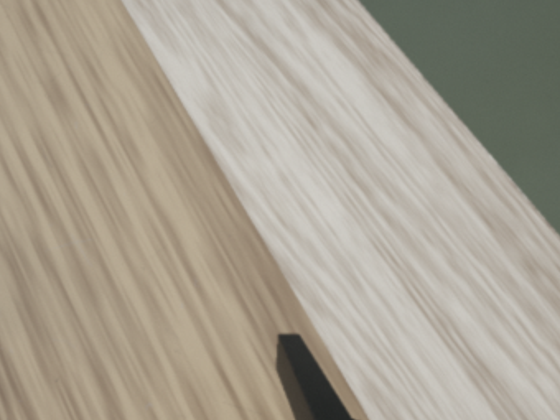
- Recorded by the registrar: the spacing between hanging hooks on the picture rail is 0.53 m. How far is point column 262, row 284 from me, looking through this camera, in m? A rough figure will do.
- 0.29 m
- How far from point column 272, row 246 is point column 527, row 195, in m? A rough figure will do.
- 0.77 m
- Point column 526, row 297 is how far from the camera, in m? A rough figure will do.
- 0.29 m
